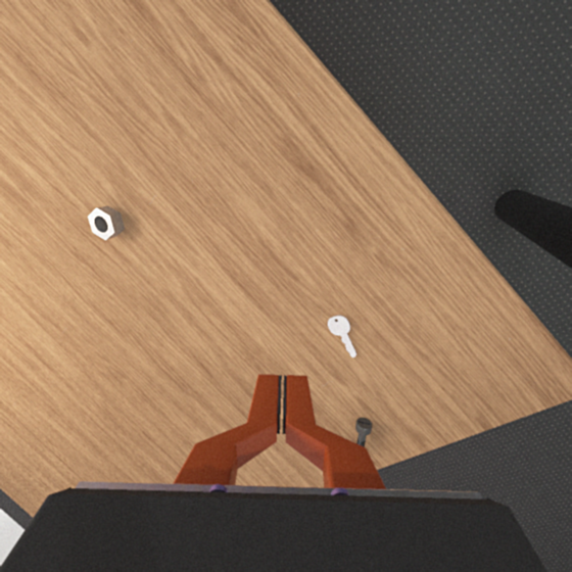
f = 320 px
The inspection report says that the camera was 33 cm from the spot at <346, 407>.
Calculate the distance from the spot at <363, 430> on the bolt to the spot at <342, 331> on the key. 10.6 cm
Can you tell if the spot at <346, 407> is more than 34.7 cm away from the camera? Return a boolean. False
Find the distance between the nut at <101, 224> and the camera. 32.6 cm
